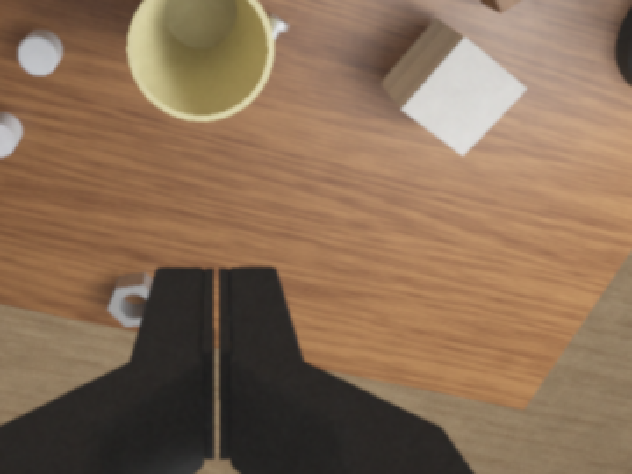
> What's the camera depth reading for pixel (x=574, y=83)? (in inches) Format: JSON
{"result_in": 19.8}
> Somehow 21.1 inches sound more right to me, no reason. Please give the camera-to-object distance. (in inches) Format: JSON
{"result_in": 19.8}
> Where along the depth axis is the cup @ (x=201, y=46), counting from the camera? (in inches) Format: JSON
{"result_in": 17.3}
